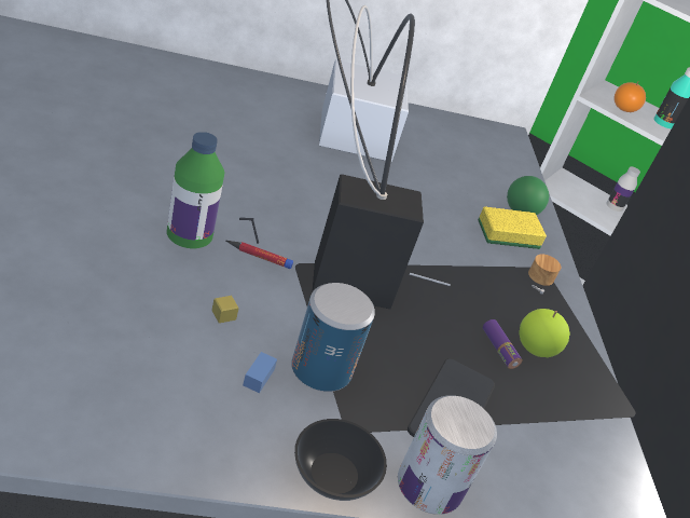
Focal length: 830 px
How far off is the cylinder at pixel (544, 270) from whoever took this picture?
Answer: 121 centimeters
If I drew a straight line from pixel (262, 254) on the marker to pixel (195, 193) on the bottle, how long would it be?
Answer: 13 centimeters
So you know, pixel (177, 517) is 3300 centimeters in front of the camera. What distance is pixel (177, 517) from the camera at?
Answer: About 185 centimeters, going by the photo. Is 3300 centimeters a typo?
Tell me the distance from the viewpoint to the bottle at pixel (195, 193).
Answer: 104 centimeters
